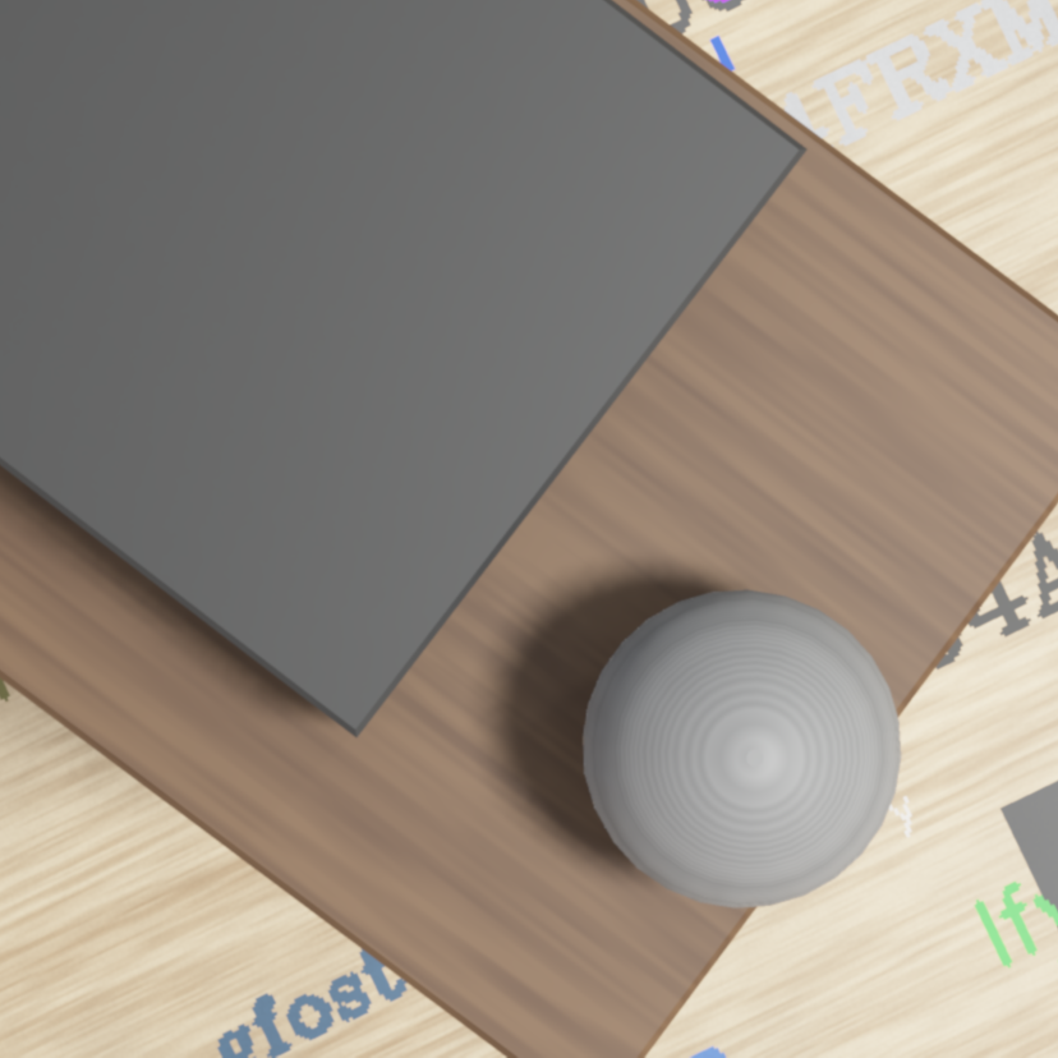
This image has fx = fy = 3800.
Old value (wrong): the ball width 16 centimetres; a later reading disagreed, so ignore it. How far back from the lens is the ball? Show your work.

True span: about 3.9 cm
Edges: (585, 722), (897, 775)
Span in pixels = sqrt((897 - 585)^2 + (775 - 722)^2) = 316 px
Distance = focal length * true span / span in pixels = 3800 * 3.9 / 316 = 46.9 cm
